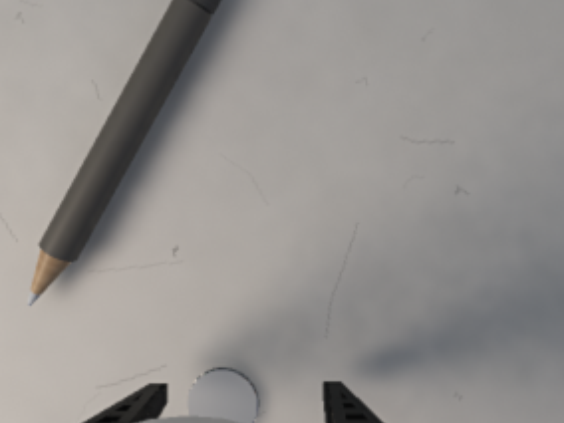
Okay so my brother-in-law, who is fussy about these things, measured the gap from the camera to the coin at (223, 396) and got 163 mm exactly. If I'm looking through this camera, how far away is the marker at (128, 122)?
The marker at (128, 122) is at a depth of 148 mm.
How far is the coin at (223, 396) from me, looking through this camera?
The camera sees the coin at (223, 396) at a depth of 163 mm.
